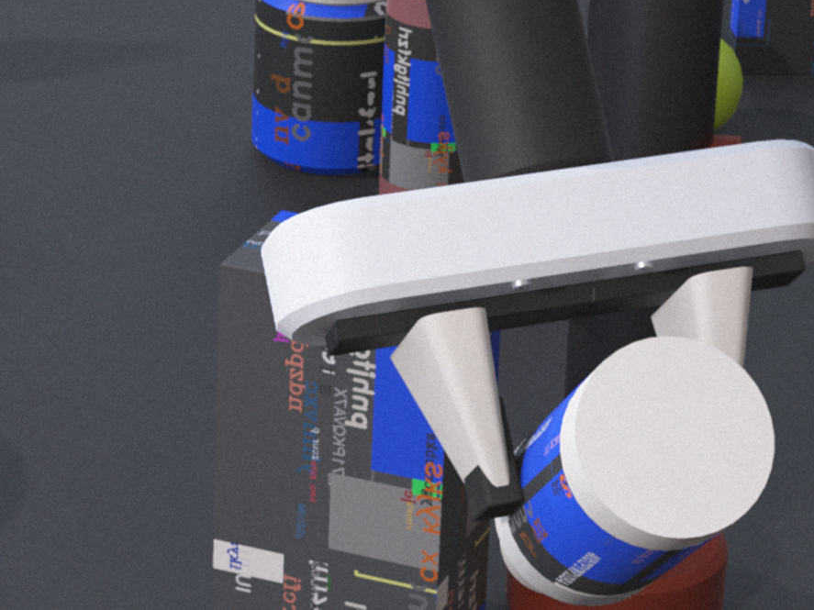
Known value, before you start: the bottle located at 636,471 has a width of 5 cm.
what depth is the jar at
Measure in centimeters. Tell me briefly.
The depth is 201.2 cm.
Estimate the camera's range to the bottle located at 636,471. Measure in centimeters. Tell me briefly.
90.6 cm from the camera.
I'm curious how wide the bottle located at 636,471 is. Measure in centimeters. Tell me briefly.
5 cm
